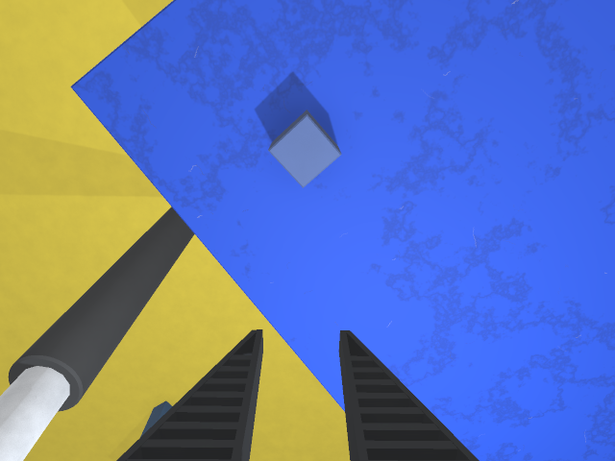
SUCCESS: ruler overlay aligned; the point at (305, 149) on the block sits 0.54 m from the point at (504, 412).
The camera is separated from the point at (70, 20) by 1.39 m.
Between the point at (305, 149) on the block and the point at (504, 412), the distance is 0.54 m.
